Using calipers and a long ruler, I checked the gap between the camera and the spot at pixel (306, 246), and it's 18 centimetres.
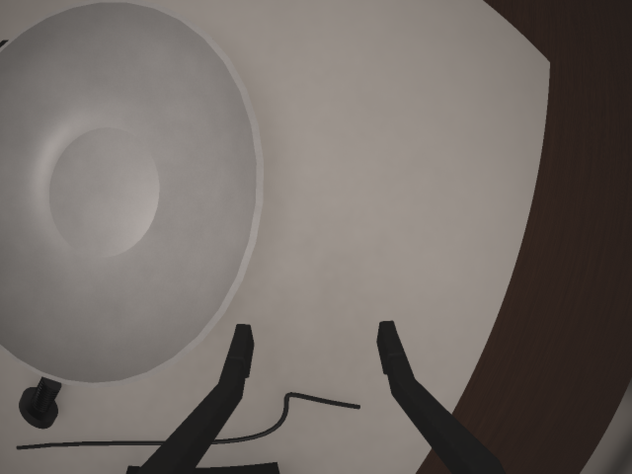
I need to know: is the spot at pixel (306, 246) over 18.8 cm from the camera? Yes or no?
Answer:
No
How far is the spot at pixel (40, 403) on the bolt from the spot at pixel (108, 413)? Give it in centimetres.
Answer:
4.8
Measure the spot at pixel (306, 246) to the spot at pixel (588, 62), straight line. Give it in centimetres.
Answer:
222.5
